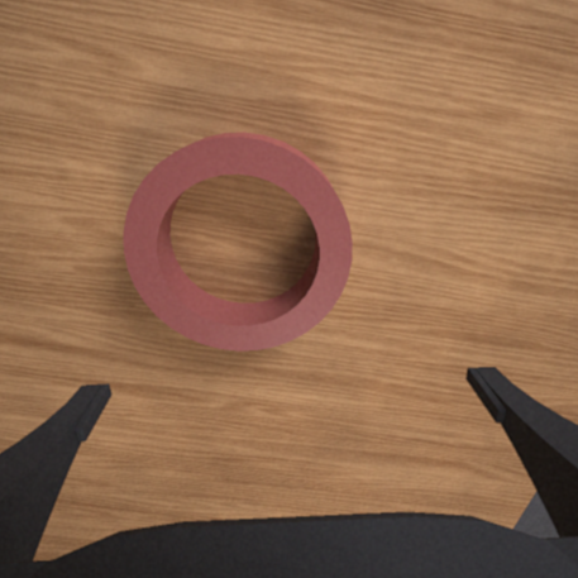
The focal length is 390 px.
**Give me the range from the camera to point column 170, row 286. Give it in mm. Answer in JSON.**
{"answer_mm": 189}

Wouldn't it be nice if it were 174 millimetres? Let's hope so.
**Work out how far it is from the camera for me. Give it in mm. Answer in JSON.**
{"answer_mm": 189}

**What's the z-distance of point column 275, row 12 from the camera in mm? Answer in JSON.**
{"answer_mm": 157}

